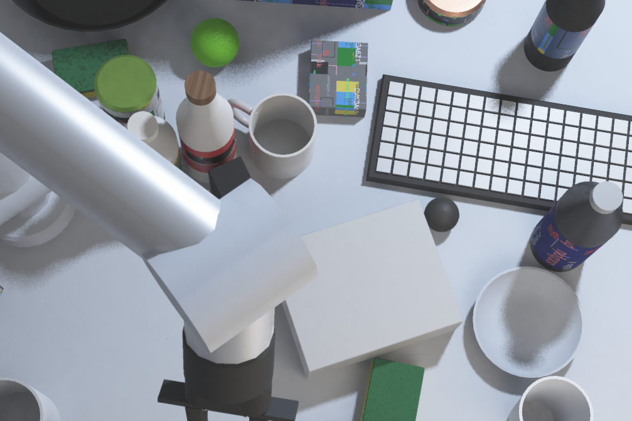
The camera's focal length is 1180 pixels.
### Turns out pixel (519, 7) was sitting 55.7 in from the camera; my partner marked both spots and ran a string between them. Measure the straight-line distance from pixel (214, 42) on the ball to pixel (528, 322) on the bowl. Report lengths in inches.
18.6

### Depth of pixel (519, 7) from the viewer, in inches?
55.7

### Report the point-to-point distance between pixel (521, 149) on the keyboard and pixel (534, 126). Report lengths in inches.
1.2

